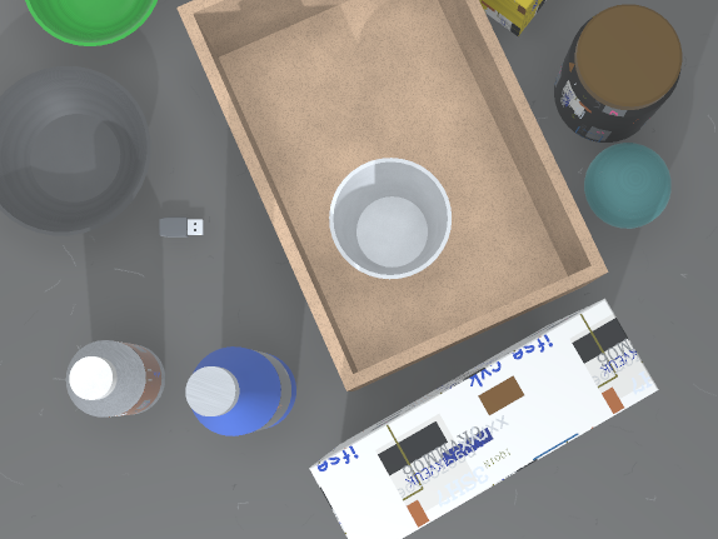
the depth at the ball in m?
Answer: About 0.916 m
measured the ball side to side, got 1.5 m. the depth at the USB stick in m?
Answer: About 0.968 m
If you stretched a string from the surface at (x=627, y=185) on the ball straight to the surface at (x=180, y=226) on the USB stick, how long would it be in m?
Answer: About 0.35 m
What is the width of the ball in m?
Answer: That 1.5 m doesn't fit this picture. I'd estimate 0.065 m.
